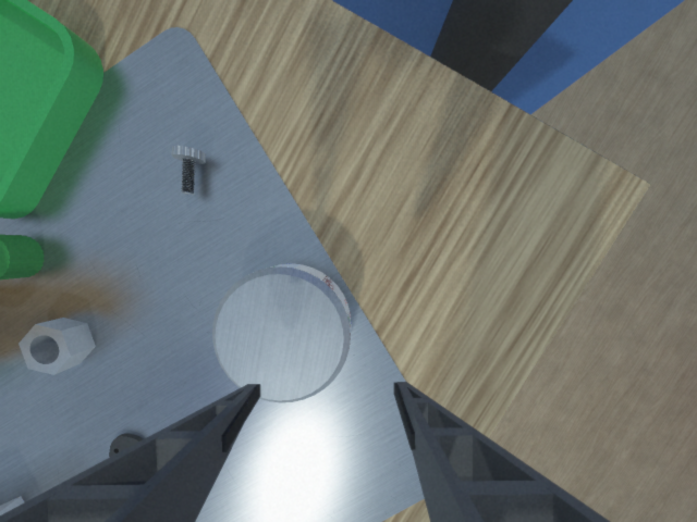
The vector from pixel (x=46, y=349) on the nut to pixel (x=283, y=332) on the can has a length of 18.3 cm.
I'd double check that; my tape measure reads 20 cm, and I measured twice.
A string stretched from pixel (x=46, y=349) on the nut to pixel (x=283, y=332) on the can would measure 20 cm.
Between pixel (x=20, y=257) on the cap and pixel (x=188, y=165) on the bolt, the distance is 14.6 cm.
